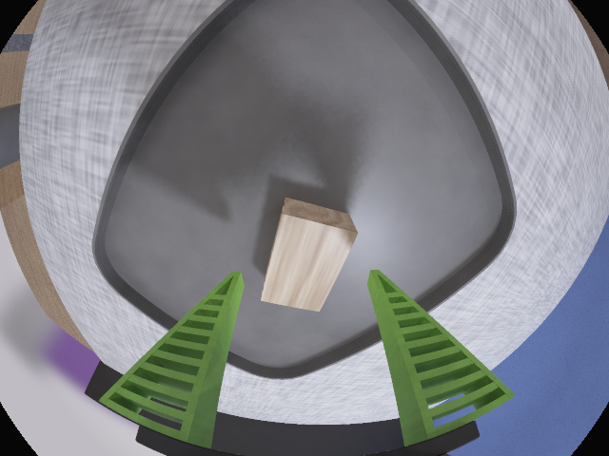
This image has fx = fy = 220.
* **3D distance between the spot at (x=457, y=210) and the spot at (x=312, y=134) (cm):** 10.7
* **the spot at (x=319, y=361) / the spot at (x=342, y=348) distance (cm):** 3
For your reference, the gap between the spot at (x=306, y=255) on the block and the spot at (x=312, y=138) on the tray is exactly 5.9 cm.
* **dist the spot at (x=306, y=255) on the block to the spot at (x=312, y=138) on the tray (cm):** 5.9
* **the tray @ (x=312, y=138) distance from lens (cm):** 10.3
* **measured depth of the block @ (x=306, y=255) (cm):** 10.9
